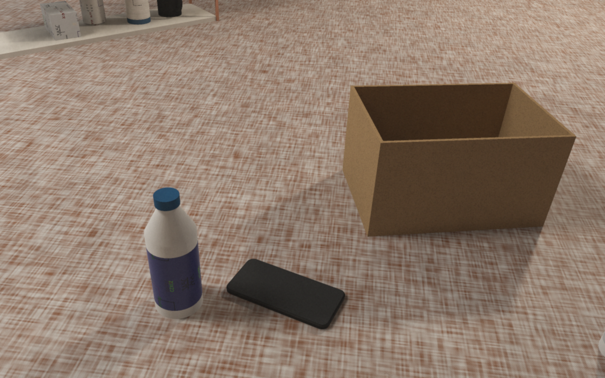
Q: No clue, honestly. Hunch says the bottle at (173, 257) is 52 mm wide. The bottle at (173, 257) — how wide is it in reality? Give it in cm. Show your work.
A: Depth ≈ 65.4 cm
Edge pixels: (147, 255), (198, 250)
Apparent size = sqrt((198 - 147)^2 + (255 - 250)^2) = 51 px
Focal length ≈ 540 px
True size = depth * apparent size / focal length = 65.4 * 51 / 540 = 6.2 cm
